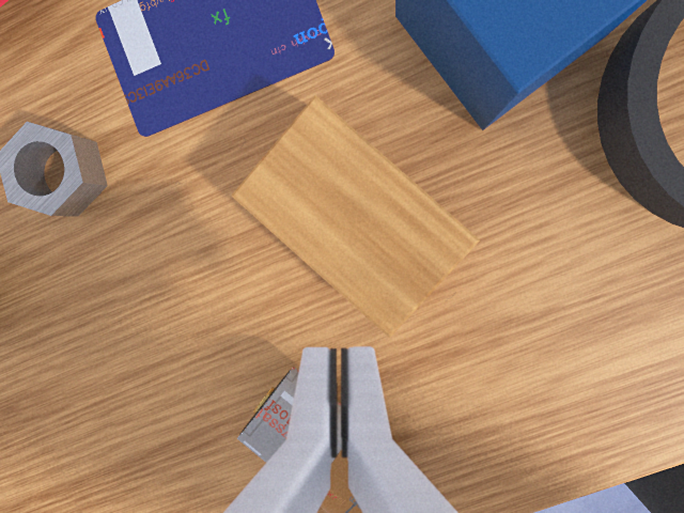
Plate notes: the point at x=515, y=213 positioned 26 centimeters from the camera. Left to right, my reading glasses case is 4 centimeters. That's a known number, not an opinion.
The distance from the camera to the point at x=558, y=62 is 18 centimeters.
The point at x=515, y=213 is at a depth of 26 centimeters.
